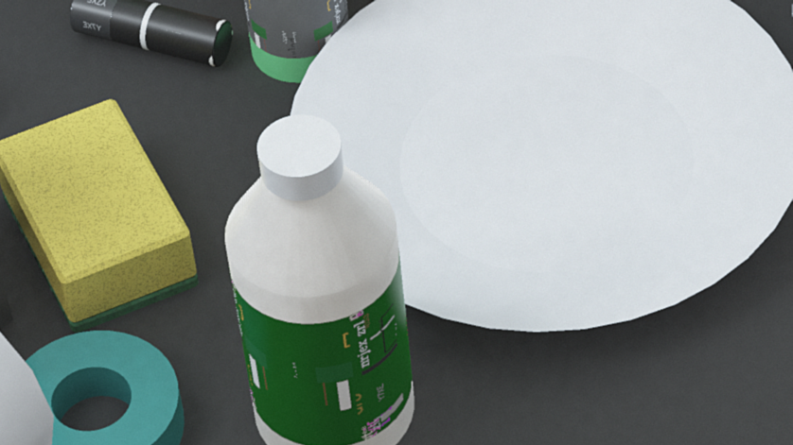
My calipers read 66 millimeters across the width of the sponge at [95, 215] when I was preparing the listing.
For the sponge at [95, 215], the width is 66 millimeters.
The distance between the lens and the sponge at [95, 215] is 1273 millimeters.
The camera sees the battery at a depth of 1368 millimeters.
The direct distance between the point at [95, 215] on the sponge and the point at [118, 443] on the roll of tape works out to 114 millimeters.
